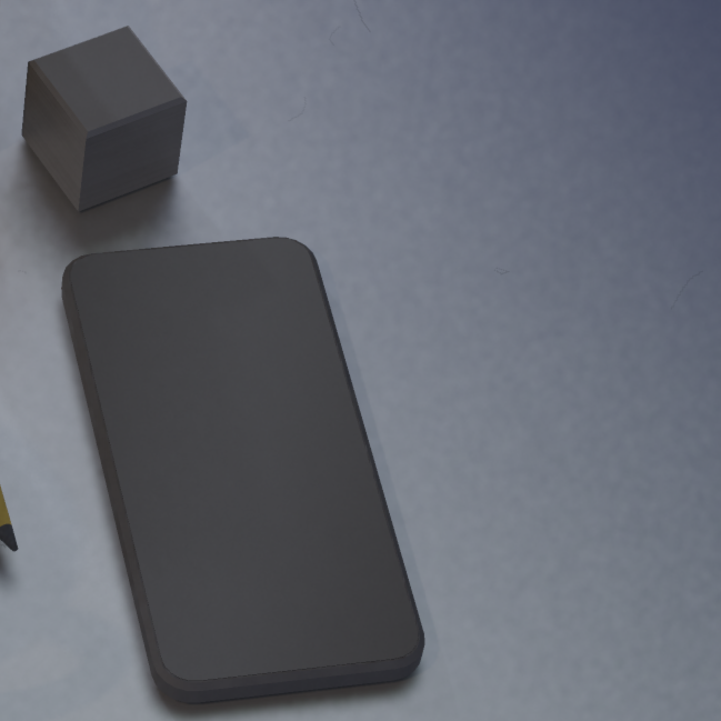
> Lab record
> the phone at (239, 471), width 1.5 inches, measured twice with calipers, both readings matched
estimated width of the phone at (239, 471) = 1.5 inches
